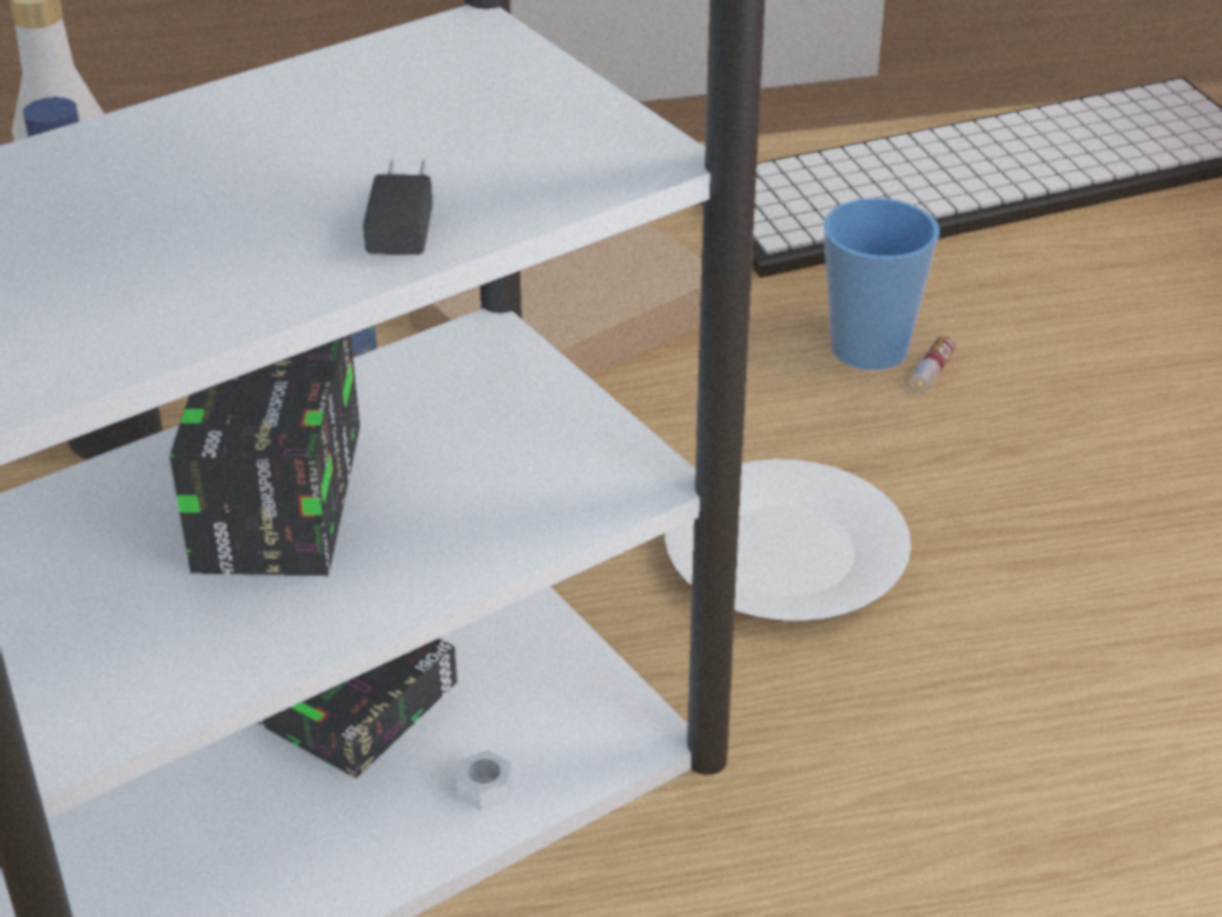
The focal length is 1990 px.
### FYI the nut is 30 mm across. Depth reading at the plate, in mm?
That's 1309 mm.

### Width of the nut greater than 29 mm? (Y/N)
Y

